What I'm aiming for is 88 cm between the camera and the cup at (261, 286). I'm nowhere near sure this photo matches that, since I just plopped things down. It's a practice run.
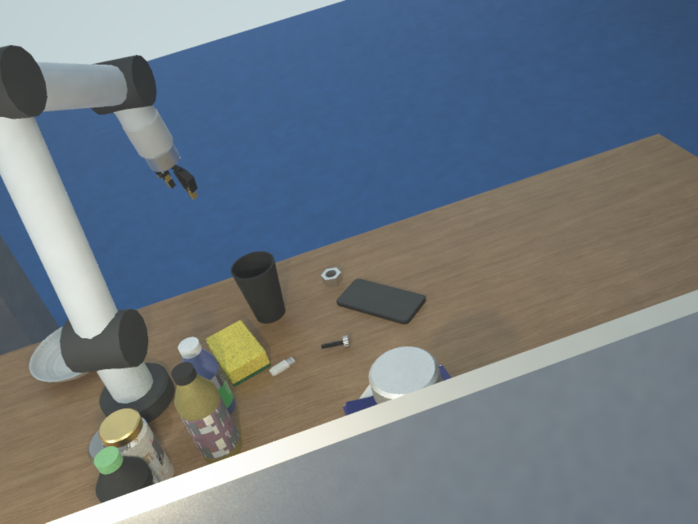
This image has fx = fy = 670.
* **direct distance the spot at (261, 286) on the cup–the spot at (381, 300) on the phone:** 20 cm
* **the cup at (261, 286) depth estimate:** 110 cm
